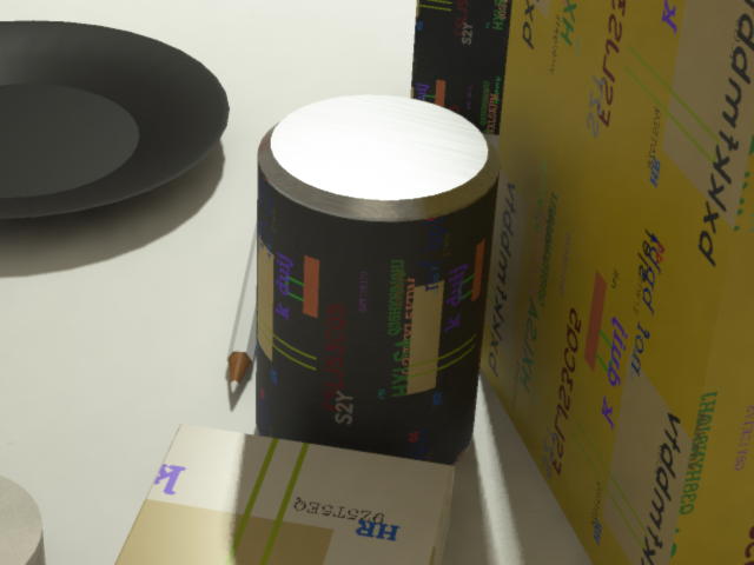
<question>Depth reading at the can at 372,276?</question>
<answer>about 47.9 centimeters</answer>
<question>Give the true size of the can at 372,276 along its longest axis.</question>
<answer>about 11.3 centimeters</answer>
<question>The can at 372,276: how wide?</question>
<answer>about 7.1 centimeters</answer>
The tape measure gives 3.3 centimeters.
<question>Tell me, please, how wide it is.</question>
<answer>3.3 centimeters</answer>
